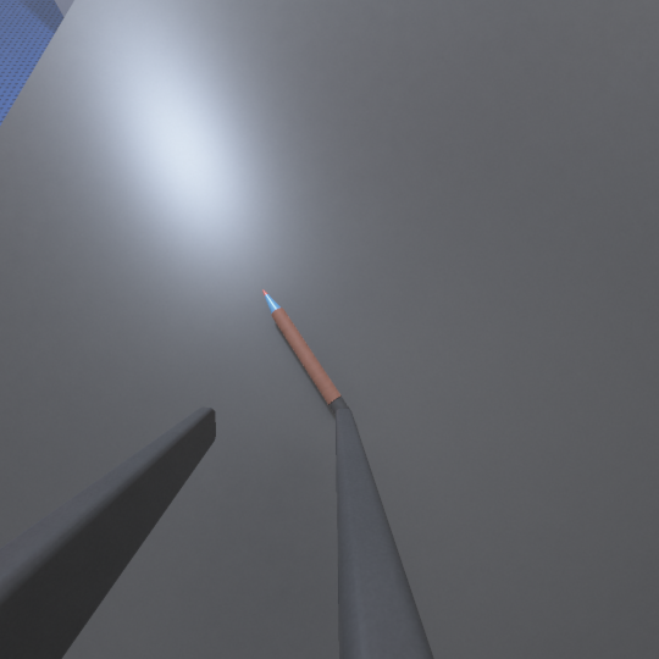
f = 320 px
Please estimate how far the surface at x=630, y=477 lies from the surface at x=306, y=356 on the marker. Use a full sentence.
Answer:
The straight-line distance between the surface at x=306, y=356 on the marker and the surface at x=630, y=477 is 9.1 inches.
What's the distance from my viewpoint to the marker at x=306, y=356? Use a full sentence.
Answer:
The marker at x=306, y=356 has a depth from the camera of 9.2 inches.
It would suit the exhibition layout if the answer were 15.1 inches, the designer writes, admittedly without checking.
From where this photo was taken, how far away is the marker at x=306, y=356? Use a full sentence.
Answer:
The z-distance from the camera to the marker at x=306, y=356 is 9.2 inches.
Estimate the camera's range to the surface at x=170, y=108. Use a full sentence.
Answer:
The distance between the lens and the surface at x=170, y=108 is 14.5 inches.
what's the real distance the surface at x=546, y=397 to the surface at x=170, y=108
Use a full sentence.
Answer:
The vector from the surface at x=546, y=397 to the surface at x=170, y=108 has a length of 18.8 inches.
